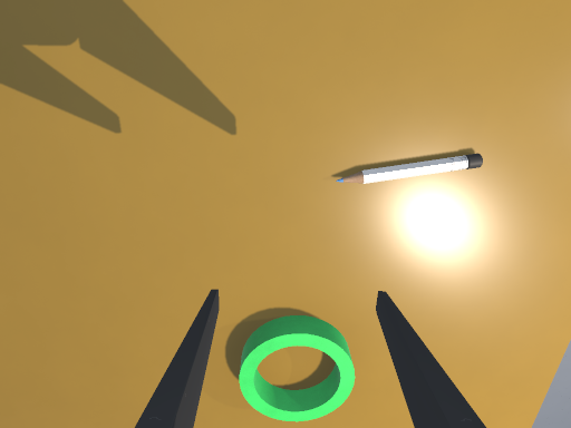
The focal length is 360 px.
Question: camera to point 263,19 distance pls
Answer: 23.1 centimeters, roughly.

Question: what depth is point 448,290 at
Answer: I'd say 31.2 centimeters.

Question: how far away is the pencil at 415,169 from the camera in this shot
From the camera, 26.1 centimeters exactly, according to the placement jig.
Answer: That's given as 26.1 centimeters.

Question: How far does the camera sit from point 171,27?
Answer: Depth: 23.2 centimeters.

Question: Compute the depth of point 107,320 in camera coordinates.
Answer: The depth is 31.5 centimeters.

